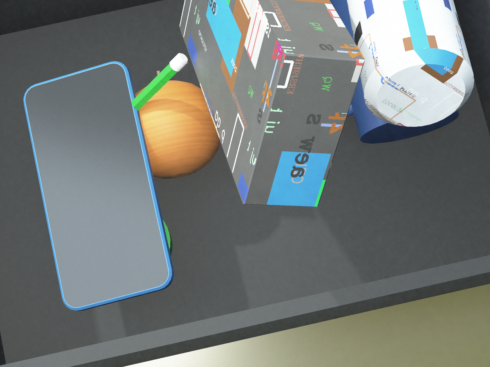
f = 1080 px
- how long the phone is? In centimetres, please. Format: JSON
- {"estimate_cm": 15.3}
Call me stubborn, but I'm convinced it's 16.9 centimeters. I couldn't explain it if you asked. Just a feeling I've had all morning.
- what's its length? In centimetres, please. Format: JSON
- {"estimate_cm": 15.3}
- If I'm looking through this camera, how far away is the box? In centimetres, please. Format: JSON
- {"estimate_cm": 52.5}
